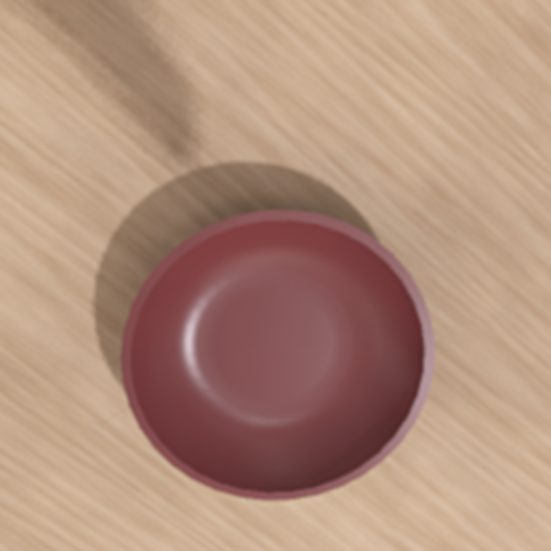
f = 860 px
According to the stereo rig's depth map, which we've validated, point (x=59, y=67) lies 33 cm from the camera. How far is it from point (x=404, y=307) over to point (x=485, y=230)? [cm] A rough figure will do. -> 5
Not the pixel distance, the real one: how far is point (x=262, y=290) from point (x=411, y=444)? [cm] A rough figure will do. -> 10
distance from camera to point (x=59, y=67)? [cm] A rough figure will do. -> 33
